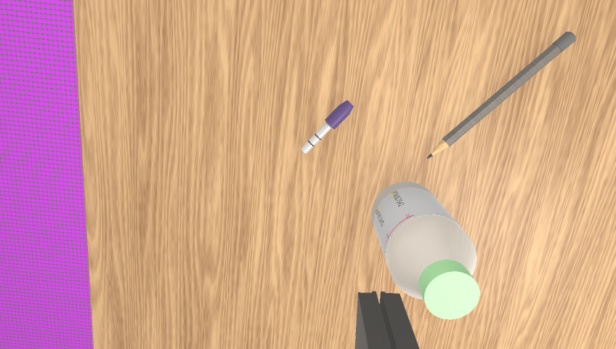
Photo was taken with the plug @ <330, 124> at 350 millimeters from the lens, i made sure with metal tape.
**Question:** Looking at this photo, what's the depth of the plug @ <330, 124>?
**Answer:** 350 millimeters

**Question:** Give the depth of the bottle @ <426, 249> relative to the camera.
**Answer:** 271 millimeters

